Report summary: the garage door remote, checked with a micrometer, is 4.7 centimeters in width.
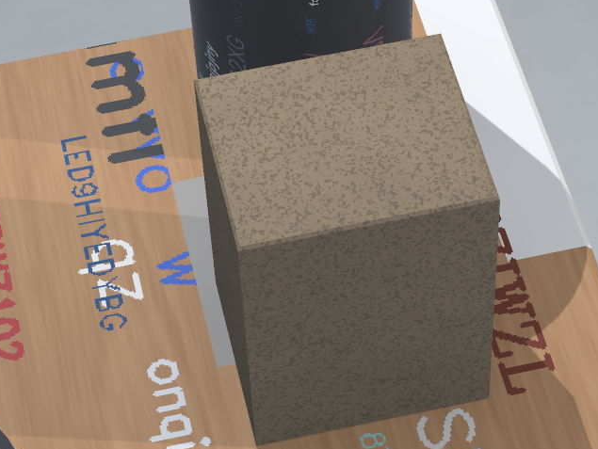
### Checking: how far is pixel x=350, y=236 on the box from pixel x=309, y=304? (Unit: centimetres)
2.7

